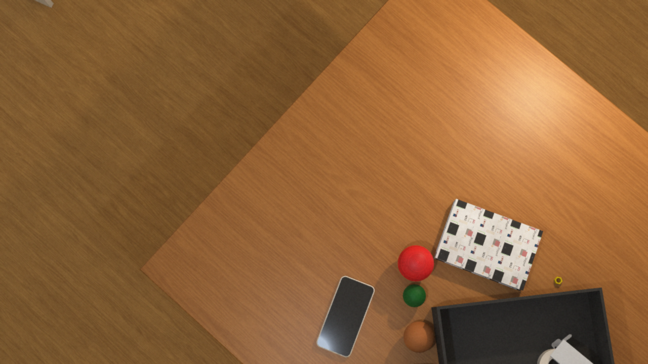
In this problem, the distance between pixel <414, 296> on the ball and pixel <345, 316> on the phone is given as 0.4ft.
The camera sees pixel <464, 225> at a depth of 4.7ft.
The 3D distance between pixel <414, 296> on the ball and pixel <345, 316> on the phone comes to 0.4ft.
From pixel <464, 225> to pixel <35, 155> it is 3.8ft.
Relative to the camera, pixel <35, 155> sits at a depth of 6.8ft.
